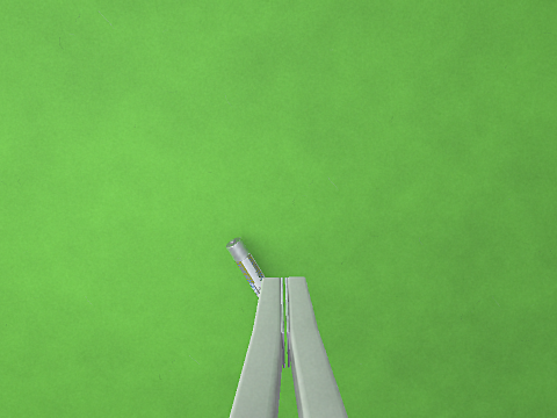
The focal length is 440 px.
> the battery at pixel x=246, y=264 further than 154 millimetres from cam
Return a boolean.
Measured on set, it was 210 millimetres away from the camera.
true
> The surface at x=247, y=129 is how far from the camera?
The camera is 197 millimetres from the surface at x=247, y=129.
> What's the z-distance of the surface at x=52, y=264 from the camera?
The depth is 208 millimetres.
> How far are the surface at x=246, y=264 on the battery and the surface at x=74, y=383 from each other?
I get 114 millimetres.
